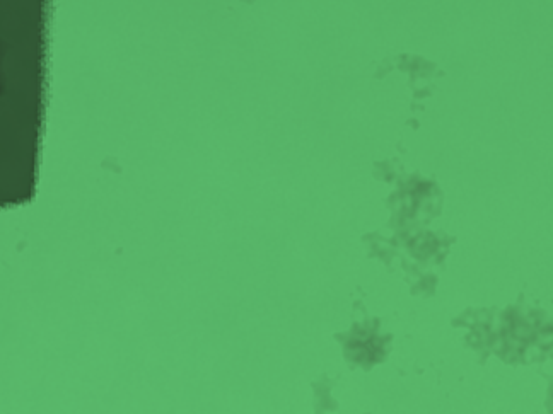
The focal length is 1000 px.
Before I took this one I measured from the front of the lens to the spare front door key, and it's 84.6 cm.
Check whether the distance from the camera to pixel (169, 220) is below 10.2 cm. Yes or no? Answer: No
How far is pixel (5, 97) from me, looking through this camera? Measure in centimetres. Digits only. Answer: 15.1
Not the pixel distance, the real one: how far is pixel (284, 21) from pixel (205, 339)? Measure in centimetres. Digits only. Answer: 5
